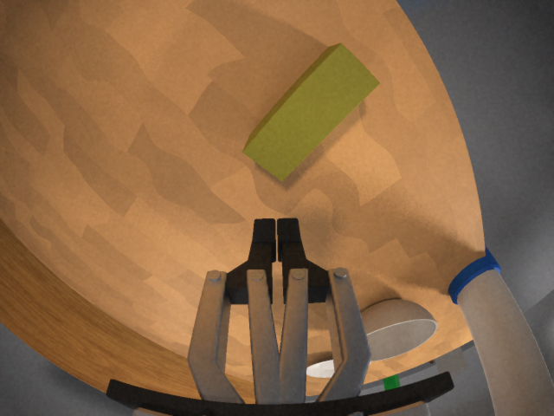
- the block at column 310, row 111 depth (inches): 5
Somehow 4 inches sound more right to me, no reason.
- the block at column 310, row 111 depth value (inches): 5
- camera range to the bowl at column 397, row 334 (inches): 12
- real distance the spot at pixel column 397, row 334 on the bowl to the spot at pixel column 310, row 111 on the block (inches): 14
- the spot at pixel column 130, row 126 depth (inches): 6
